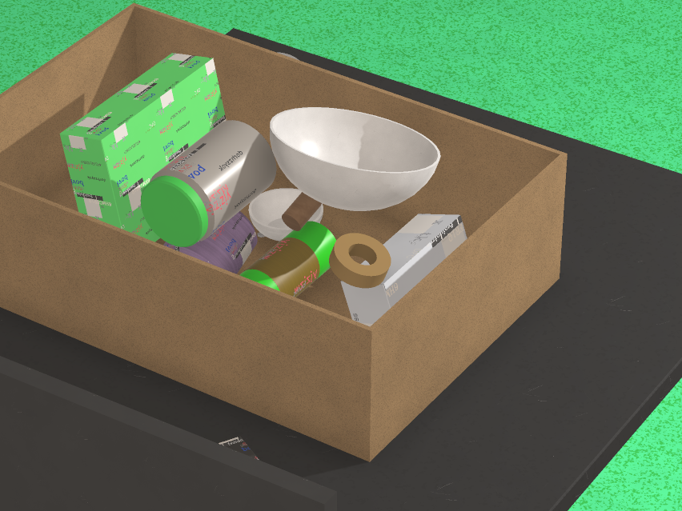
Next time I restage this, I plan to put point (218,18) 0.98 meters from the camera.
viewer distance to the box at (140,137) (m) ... 3.17
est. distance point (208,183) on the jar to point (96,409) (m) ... 0.61
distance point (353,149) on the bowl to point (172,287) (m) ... 0.33
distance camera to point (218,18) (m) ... 5.03
